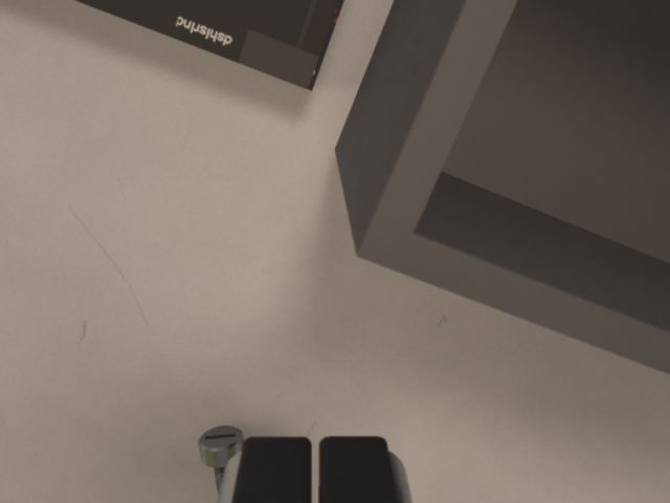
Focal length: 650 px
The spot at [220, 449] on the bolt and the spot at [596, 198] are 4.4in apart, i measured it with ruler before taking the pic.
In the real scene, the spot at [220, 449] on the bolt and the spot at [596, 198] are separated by 4.4in, point to point.
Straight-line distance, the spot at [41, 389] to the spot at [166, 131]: 3in.
